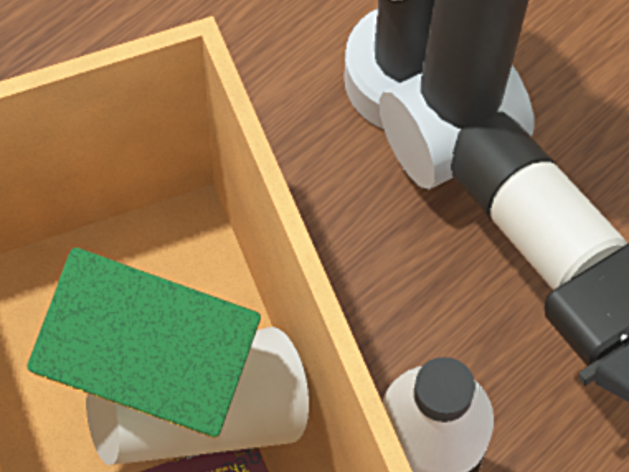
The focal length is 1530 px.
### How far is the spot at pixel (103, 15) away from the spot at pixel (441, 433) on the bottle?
Close to 42.3 centimeters.

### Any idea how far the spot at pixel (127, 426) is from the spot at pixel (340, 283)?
Looks like 20.9 centimeters.

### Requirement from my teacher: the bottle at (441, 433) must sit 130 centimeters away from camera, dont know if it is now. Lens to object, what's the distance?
77.9 centimeters, roughly.

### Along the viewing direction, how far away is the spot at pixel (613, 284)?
I'd estimate 85.6 centimeters.

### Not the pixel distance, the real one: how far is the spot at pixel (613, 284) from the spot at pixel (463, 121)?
roughly 13.5 centimeters

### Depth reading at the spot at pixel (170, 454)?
I'd say 82 centimeters.

